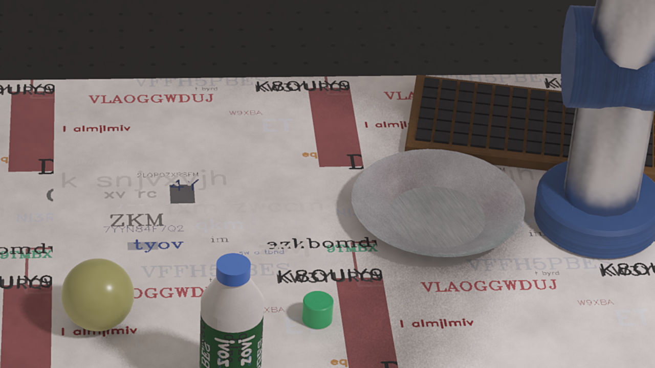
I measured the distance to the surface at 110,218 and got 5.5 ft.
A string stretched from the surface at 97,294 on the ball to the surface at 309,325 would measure 0.5 ft.
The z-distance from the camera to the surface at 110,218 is 5.5 ft.
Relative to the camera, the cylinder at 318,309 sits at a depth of 5.2 ft.
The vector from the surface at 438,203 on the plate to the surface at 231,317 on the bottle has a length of 0.9 ft.
